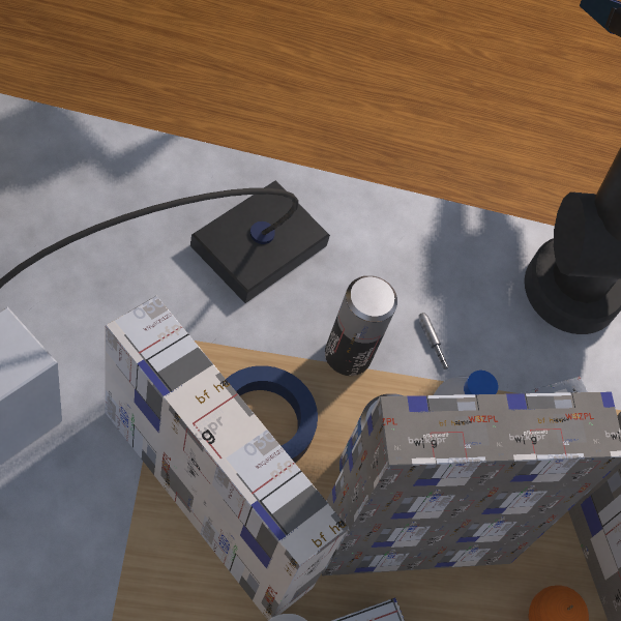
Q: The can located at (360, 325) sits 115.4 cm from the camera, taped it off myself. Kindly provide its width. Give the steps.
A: Depth ≈ 115.4 cm, as given
Opposite edges: (336, 315), (383, 335)
Apparent size = √((383 − 336)² + (335 − 315)²) = 51 px
Focal length ≈ 1110 px
True size = depth × apparent size / focal length = 115.4 × 51 / 1110 = 5.3 cm
